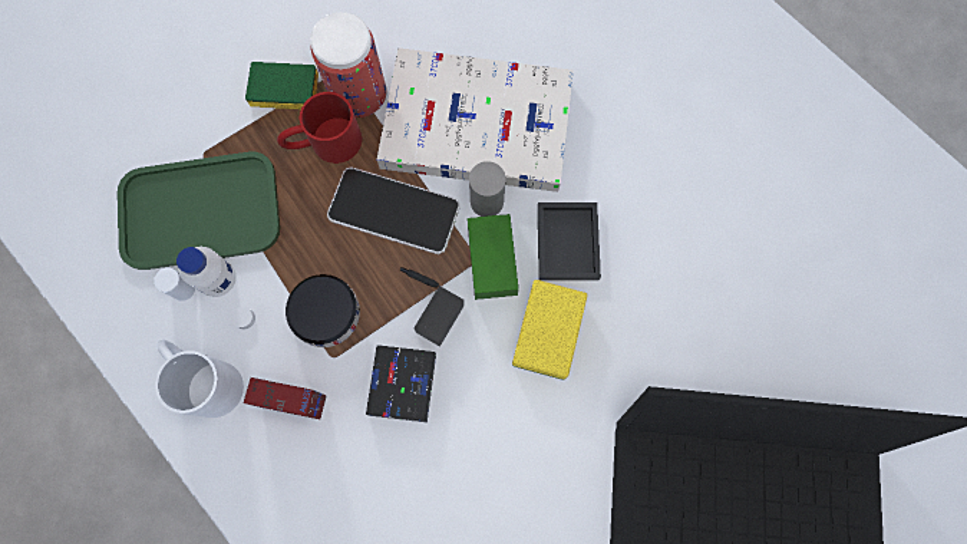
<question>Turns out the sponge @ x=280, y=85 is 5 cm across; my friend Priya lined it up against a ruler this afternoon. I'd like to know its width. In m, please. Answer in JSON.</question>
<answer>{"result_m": 0.05}</answer>
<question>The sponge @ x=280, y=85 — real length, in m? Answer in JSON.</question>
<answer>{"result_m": 0.073}</answer>
